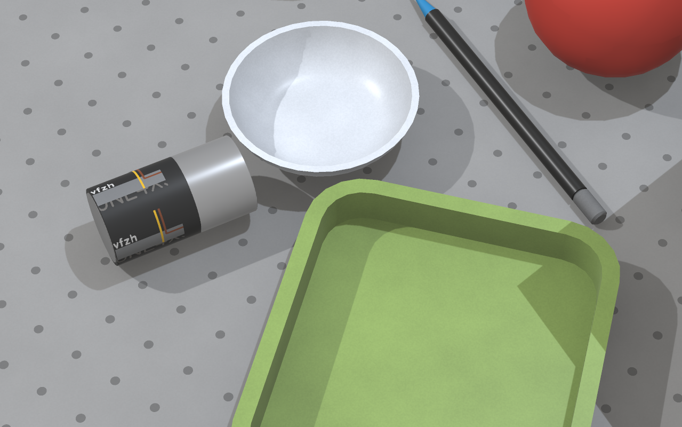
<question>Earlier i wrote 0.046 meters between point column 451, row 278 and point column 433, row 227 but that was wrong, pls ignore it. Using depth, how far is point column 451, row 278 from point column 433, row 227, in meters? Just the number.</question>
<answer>0.024</answer>
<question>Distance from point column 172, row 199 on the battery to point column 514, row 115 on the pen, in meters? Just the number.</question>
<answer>0.154</answer>
